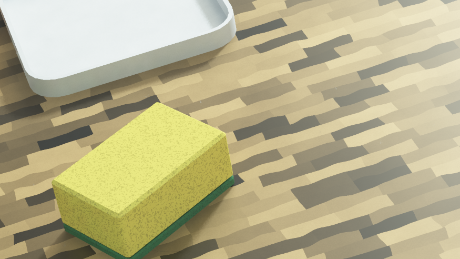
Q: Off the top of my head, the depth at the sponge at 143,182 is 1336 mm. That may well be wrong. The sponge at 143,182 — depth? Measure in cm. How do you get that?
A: True size ≈ 10.6 cm
Edge pixels: (75, 236), (212, 127)
Size in pixels = sqrt((212 - 75)^2 + (236 - 127)^2) = 175 px
Focal length ≈ 1620 px
Depth = focal length * true size / size in pixels = 1620 * 10.6 / 175 = 98.1 cm
